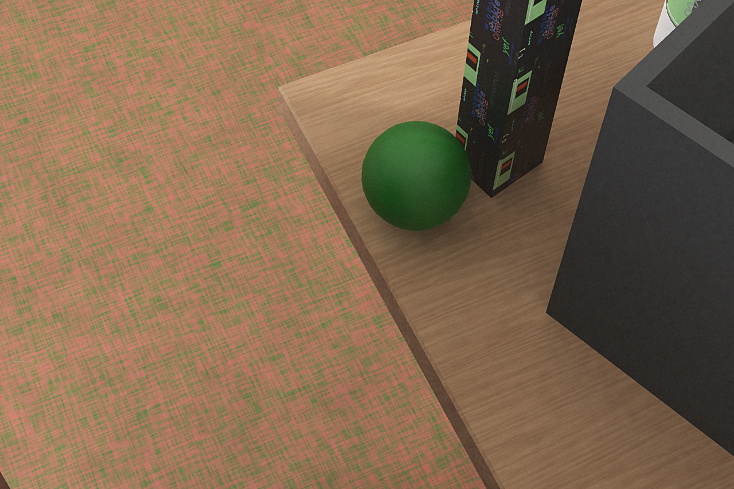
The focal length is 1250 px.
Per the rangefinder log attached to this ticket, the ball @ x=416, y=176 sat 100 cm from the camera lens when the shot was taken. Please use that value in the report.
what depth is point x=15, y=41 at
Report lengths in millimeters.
The depth is 2470 millimetres.

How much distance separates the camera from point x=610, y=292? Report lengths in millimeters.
That's 942 millimetres.

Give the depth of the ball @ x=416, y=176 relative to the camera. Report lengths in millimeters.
The camera is 1000 millimetres from the ball @ x=416, y=176.

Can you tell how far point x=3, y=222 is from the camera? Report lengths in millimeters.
2245 millimetres.

